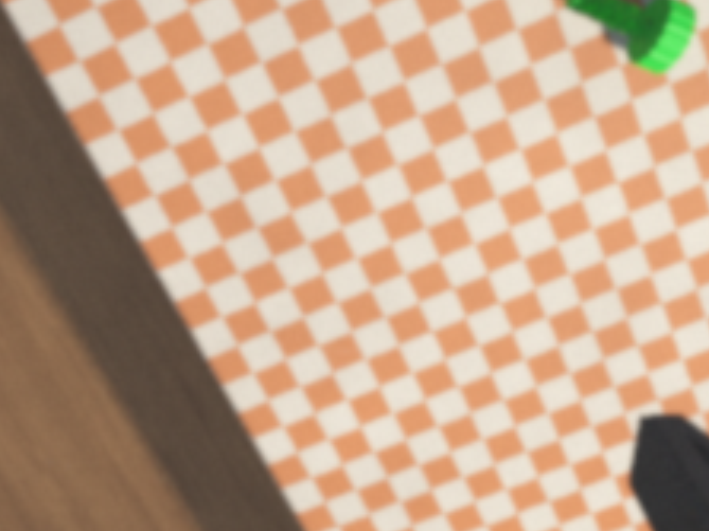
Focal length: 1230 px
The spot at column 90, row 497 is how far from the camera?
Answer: 52.8 inches
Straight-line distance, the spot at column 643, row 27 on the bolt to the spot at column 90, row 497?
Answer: 42.2 inches
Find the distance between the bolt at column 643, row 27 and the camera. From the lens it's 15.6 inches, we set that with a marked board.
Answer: 15.6 inches
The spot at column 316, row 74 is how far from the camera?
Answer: 16 inches
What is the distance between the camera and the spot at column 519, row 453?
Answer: 19.1 inches
